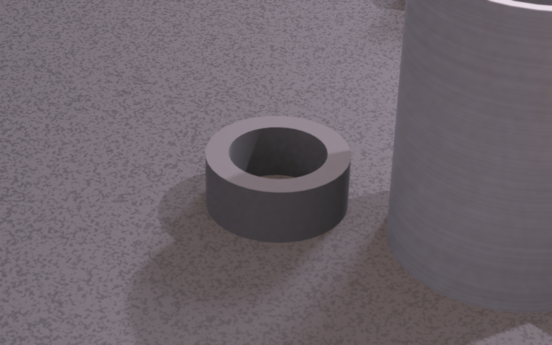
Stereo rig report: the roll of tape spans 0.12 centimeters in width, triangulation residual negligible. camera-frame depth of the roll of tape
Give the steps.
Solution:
0.12 centimeters can't be right, so I'll go by the picture.
Physical size ≈ 4.6 cm
Edges: (205, 179), (349, 179)
Size in the image = 349 − 205 = 144 px
Focal length ≈ 1240 px
Distance from the camera = focal length × physical size ÷ size in the image = 1240 × 4.6 ÷ 144 = 39.6 cm
